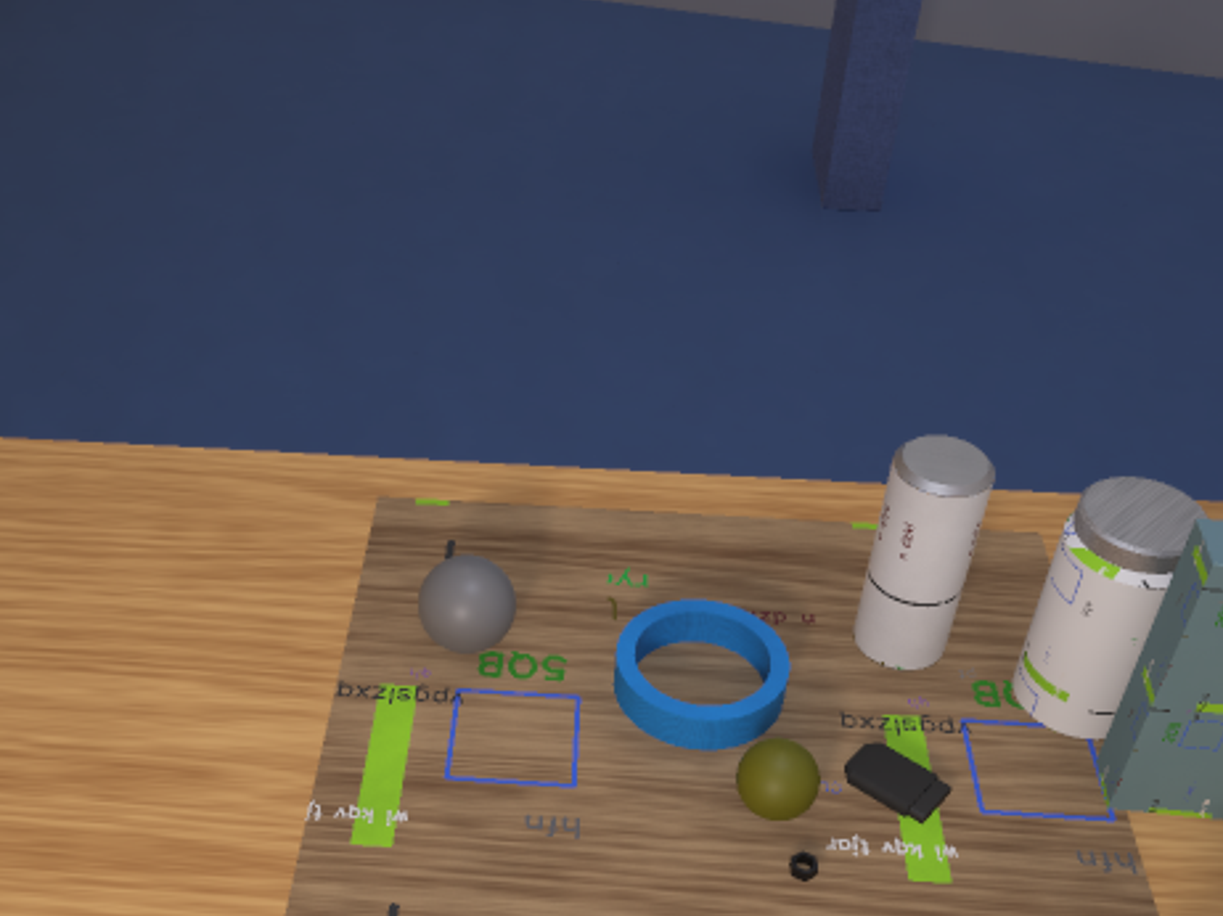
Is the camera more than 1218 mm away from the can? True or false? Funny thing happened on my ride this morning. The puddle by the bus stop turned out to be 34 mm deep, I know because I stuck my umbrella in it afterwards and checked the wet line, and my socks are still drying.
false

